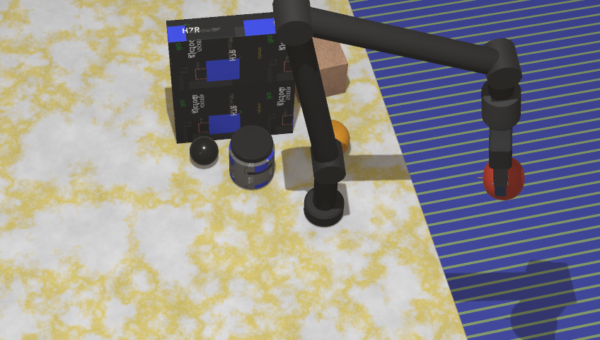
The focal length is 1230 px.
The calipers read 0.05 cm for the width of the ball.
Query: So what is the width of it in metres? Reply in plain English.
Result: It looks closer to 0.05 meters, so I'd double-check that 0.05 cm.
